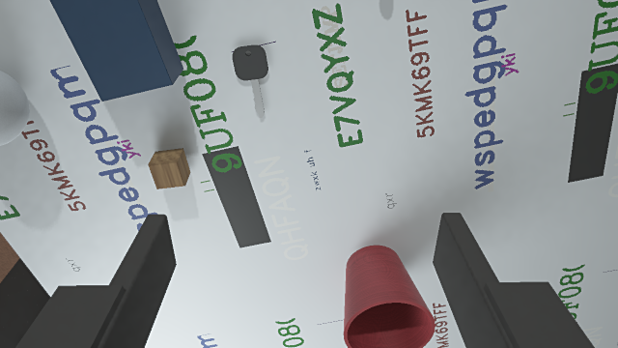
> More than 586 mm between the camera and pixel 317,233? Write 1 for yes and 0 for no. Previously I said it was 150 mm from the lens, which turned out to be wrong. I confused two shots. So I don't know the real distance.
0
